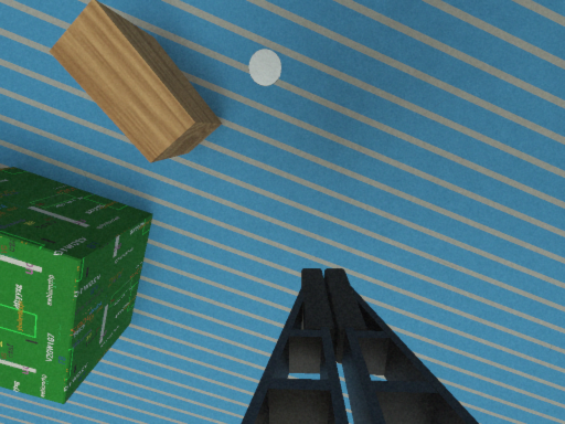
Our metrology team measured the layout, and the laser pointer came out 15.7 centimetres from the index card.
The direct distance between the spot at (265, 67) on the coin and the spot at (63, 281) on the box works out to 17.1 centimetres.
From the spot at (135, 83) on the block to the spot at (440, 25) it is 18 centimetres.
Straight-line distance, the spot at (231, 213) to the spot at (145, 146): 8.2 centimetres.
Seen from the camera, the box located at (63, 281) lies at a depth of 13.7 centimetres.
